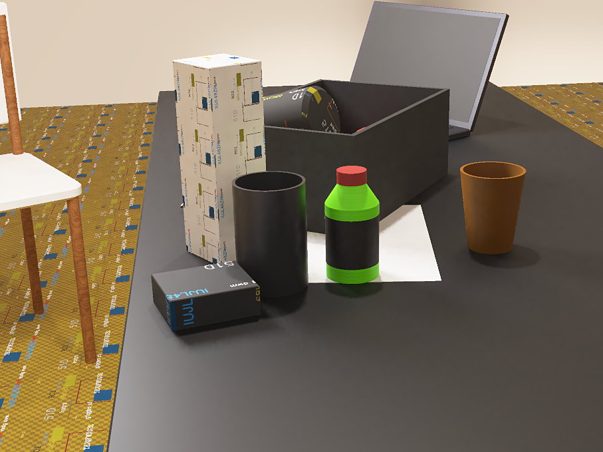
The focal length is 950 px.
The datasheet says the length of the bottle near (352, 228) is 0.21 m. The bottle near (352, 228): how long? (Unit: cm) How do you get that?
Physical size = 21.0 cm (your figure)
Answer: 21.0 cm
